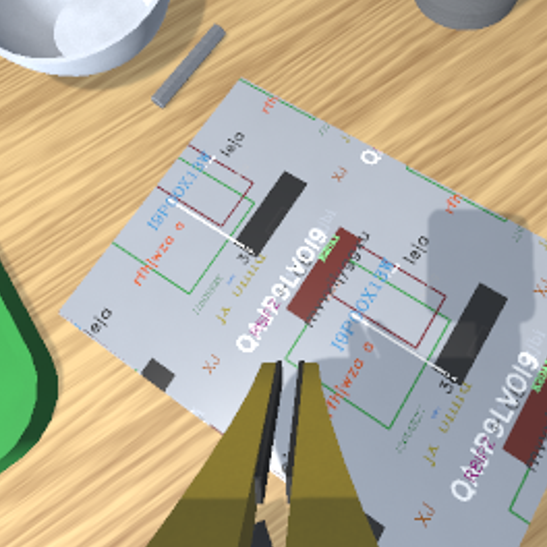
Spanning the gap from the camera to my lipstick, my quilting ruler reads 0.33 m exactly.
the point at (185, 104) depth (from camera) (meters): 0.259
